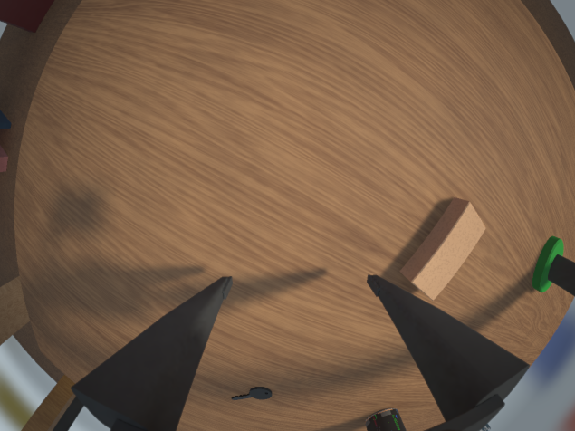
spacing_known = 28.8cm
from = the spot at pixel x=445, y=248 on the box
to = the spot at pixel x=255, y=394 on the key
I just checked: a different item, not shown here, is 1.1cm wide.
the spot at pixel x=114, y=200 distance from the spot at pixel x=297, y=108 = 19.3cm
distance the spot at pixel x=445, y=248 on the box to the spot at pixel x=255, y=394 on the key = 28.8cm
